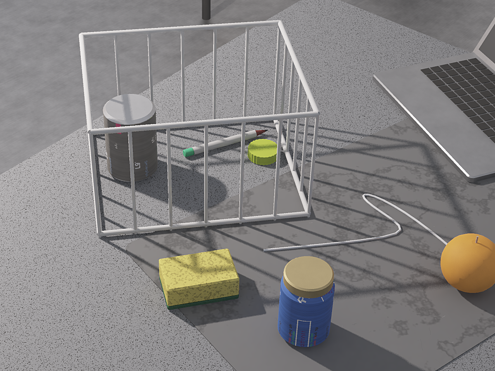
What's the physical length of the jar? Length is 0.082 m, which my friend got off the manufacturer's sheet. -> 0.082 m.
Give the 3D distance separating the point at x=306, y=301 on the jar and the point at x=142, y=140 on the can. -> 0.283 m.
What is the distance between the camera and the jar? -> 0.832 m.
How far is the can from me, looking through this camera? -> 1.014 m.
